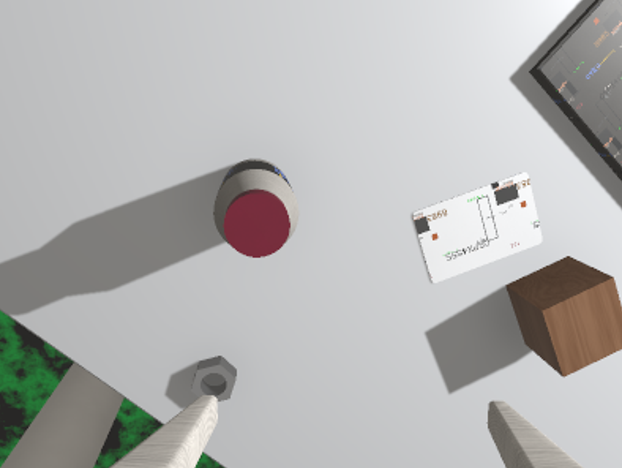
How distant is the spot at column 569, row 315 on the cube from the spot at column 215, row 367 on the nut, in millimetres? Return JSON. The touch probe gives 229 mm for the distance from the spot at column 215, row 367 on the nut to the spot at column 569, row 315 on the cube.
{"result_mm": 229}
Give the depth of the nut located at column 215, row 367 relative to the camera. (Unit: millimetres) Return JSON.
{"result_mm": 352}
